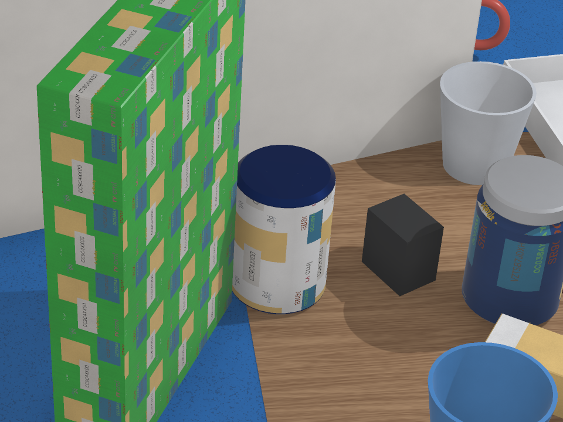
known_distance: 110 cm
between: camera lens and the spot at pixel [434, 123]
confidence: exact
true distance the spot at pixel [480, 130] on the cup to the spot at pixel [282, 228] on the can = 19.7 cm
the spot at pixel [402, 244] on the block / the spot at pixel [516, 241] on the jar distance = 7.9 cm
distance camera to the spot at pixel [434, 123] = 110 cm
